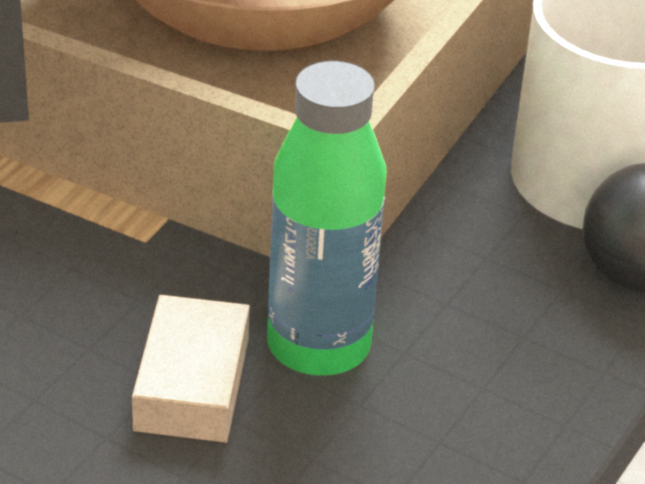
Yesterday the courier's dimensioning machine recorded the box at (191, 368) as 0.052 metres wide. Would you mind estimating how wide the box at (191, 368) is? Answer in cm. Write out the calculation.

Physical size ~ 5.2 cm (as stated)
No estimate is needed, so the answer is 5.2 cm.
